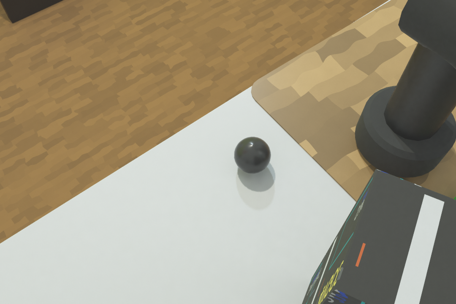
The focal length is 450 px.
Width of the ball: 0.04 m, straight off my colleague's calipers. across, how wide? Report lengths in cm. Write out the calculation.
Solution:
Physical size ≈ 4.0 cm (as stated)
No estimate is needed, so the answer is 4.0 cm.
